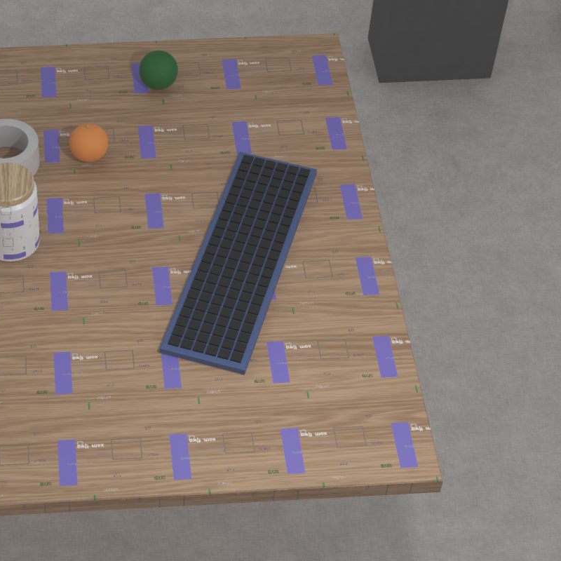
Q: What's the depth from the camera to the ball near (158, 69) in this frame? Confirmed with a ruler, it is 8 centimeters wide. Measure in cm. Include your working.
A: Actual size ≈ 8.0 cm (given)
Edges: (139, 70), (177, 70)
Size in the image = 177 − 139 = 38 px
Focal length ≈ 1590 px
Distance = focal length × actual size / size in the image = 1590 × 8.0 / 38 = 334.7 cm
